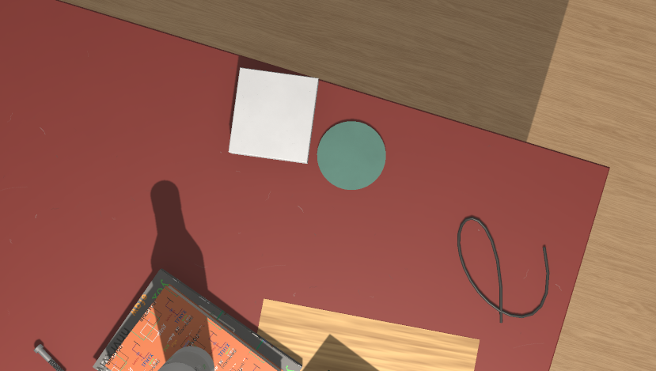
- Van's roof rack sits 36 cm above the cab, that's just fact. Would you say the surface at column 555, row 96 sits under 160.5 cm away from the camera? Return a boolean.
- False
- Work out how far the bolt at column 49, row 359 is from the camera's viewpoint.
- Roughly 119.6 cm from the viewpoint.
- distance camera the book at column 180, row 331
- Maybe 116.4 cm.
